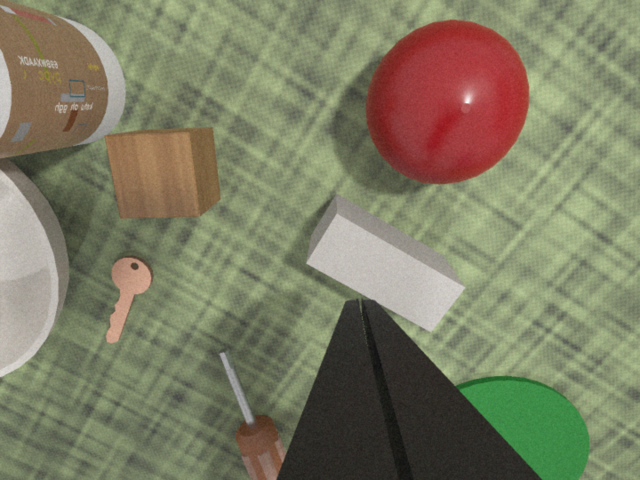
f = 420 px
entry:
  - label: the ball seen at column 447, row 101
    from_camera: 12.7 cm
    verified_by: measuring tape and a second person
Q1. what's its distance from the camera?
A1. 12.7 cm

